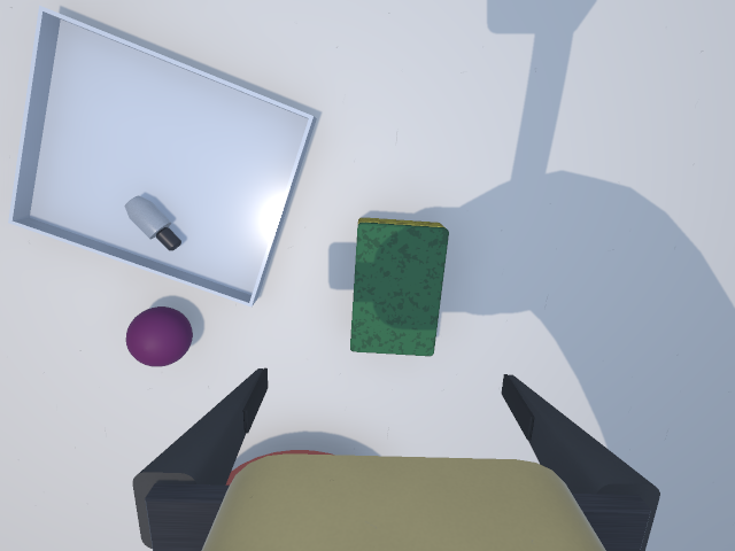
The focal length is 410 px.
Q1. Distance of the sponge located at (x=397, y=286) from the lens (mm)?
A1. 258 mm.

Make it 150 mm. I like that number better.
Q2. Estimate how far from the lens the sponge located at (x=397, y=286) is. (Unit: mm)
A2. 258 mm.

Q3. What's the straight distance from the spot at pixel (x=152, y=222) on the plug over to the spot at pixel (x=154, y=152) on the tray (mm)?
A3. 45 mm.

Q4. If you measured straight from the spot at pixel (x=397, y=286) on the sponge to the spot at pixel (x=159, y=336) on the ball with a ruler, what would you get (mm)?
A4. 152 mm.

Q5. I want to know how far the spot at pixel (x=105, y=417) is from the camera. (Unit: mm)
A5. 314 mm.

